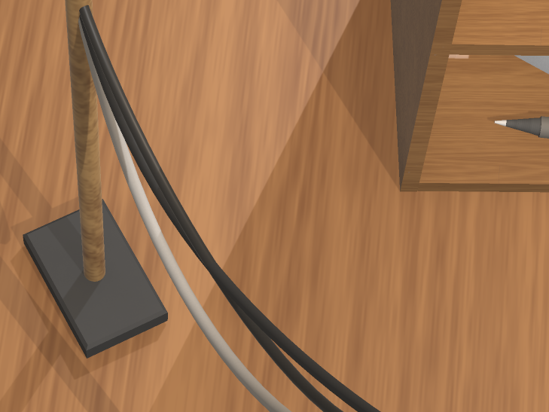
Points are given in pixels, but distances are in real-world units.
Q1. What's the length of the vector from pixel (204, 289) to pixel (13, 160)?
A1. roughly 14.2 cm

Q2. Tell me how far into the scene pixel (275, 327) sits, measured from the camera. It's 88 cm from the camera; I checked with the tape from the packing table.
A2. From what you told me, 88 cm.

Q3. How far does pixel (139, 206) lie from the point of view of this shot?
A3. That's 100.4 cm.

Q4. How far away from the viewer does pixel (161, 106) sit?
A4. The camera is 126.7 cm from pixel (161, 106).

